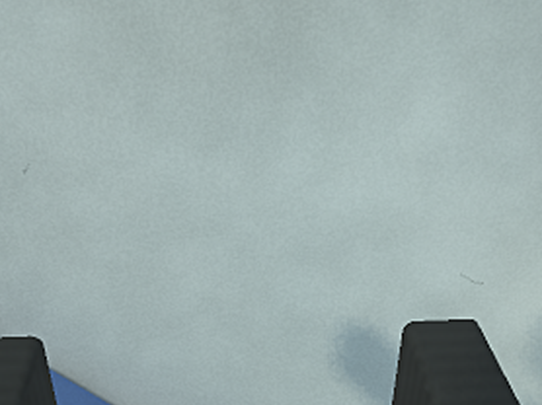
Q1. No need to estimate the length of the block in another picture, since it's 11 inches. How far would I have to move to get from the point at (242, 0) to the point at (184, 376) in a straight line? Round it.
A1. 4 inches.

